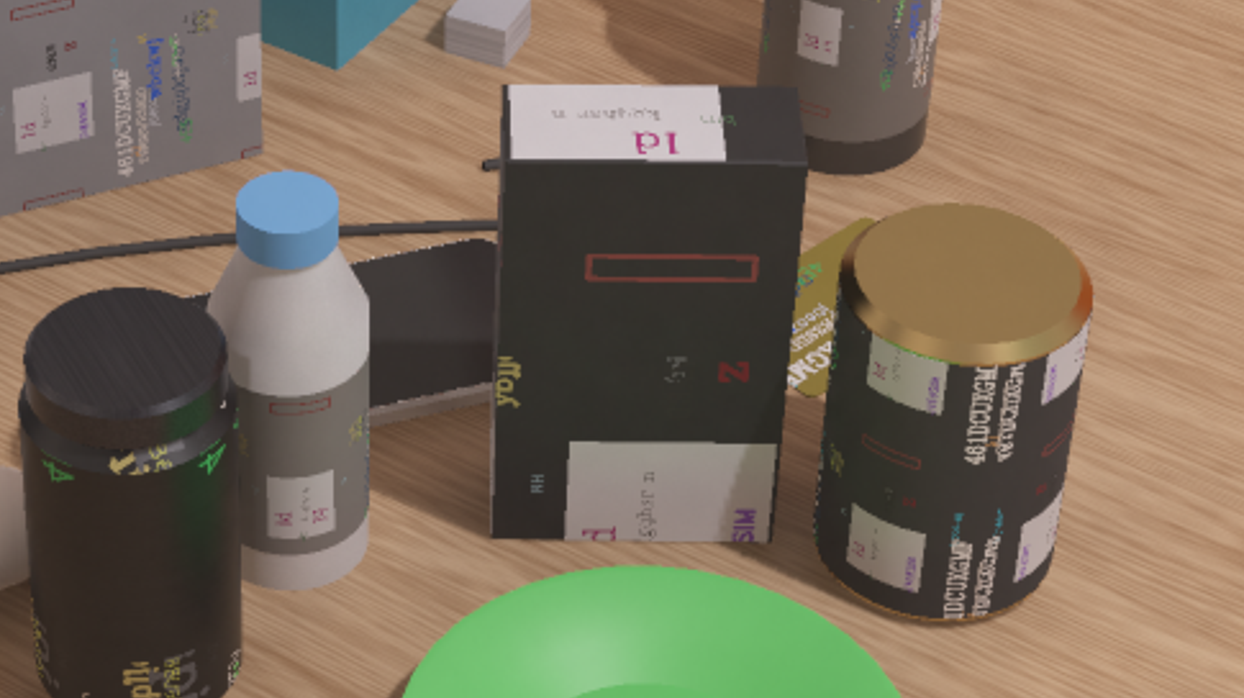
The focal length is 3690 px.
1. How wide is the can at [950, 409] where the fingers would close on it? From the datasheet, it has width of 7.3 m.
About 7.3 cm, going by the photo. Is 7.3 m a typo?
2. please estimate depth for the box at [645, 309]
109.6 cm
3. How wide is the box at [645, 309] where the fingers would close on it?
8.8 cm
